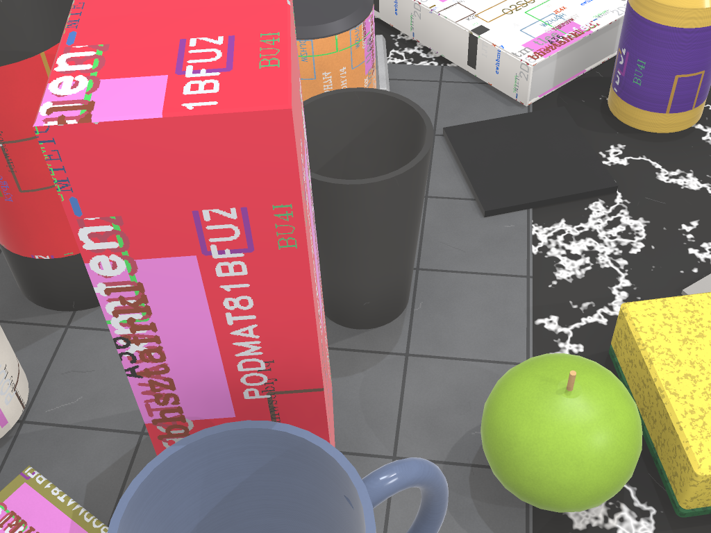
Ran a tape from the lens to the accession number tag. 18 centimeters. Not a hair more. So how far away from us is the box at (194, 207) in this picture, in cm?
24.5

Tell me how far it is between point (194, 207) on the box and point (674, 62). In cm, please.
37.2

